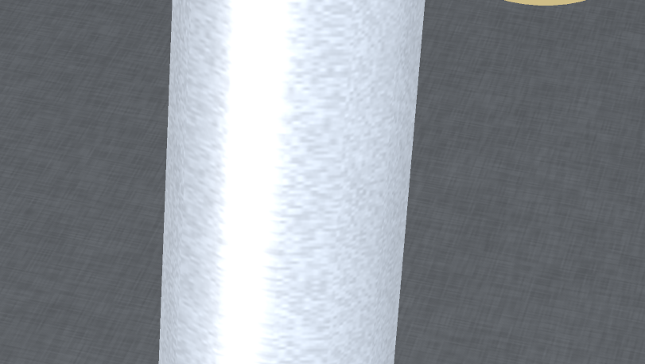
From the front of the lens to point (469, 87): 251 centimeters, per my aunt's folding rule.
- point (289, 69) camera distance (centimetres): 46
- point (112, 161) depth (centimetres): 240
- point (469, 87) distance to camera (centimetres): 251
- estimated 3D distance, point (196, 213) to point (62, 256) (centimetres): 181
